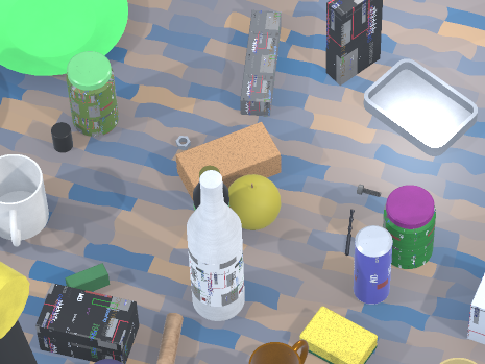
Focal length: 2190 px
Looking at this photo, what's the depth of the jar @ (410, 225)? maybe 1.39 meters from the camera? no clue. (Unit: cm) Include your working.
Actual size ≈ 7.3 cm
Opposite edges: (383, 226), (434, 226)
Apparent size = 434 - 383 = 51 px
Depth = focal length * actual size / apparent size = 2190 * 7.3 / 51 = 313.5 cm
